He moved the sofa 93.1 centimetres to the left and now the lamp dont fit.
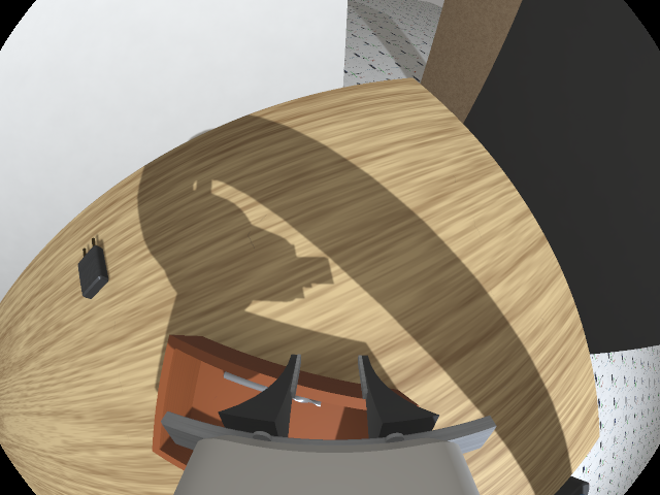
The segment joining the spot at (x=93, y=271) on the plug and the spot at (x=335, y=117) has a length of 29.2 centimetres.
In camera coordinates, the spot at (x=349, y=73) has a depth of 132.8 centimetres.
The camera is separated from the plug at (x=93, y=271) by 14.8 centimetres.
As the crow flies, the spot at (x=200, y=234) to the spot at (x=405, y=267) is 16.5 centimetres.
